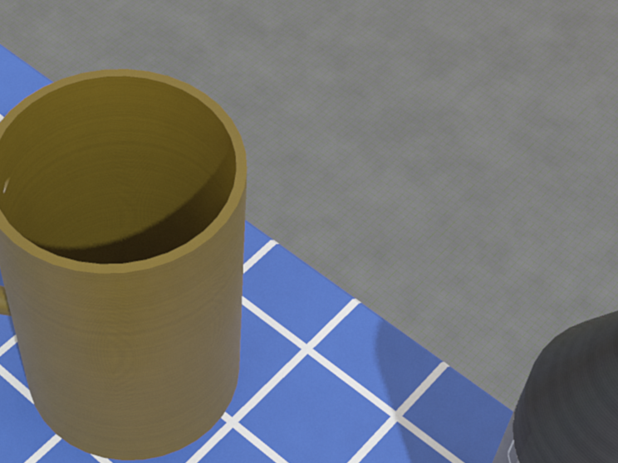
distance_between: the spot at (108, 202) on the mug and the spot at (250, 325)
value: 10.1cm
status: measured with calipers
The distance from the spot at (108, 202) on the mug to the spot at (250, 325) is 10.1cm.
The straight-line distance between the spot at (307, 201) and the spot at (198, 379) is 180.3cm.
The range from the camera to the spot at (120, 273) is 44.9cm.
